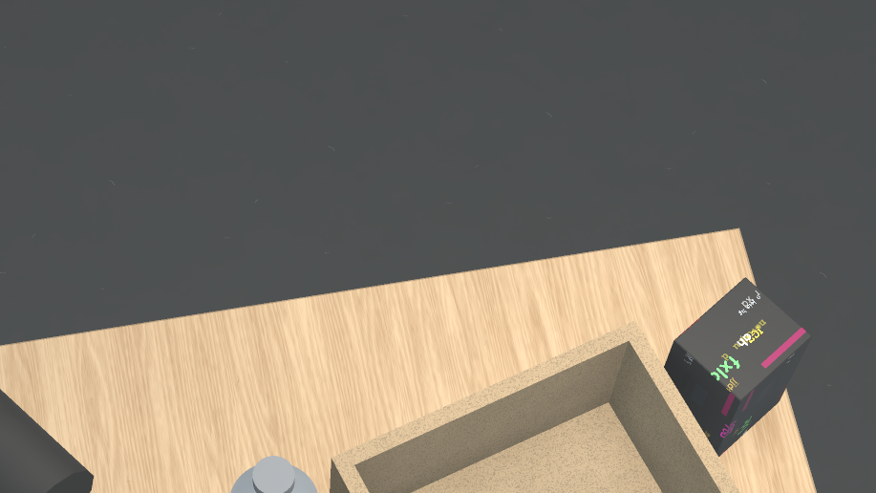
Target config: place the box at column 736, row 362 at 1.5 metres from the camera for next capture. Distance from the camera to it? It's 1.66 metres away.
